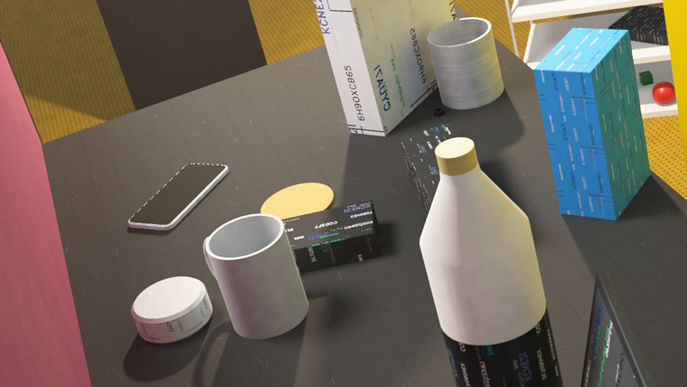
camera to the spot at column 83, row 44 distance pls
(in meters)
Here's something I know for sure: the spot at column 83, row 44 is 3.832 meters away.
The z-distance from the camera to the spot at column 83, row 44 is 3.832 meters.
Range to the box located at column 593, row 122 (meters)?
The camera is separated from the box located at column 593, row 122 by 1.067 meters.
